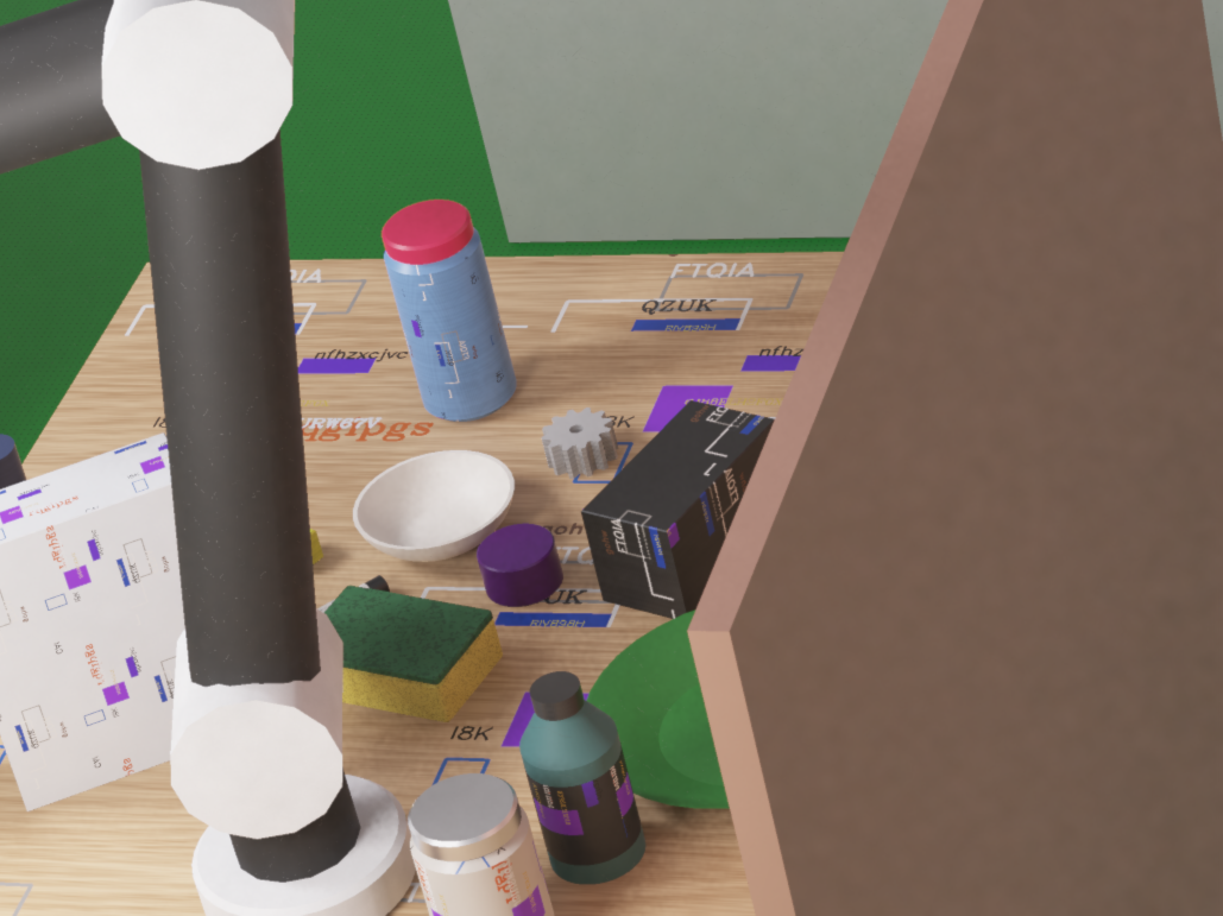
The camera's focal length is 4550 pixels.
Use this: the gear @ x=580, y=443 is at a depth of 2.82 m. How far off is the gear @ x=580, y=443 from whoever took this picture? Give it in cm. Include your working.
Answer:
Depth ≈ 282.0 cm (your figure)
There's nothing to calculate: the depth is 282.0 cm.
